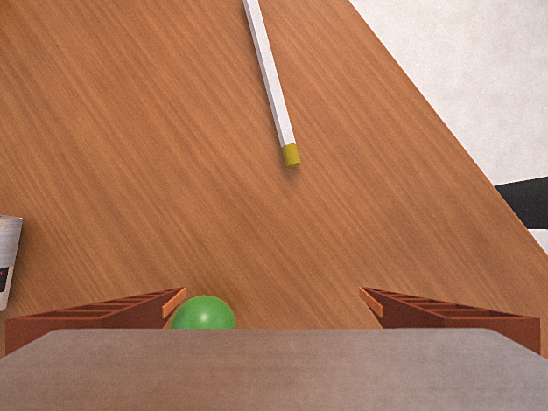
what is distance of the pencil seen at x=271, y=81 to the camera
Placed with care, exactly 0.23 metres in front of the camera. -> 0.23 metres.
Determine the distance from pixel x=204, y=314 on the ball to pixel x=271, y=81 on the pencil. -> 0.181 metres.
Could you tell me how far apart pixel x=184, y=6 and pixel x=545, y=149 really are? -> 1.512 metres.
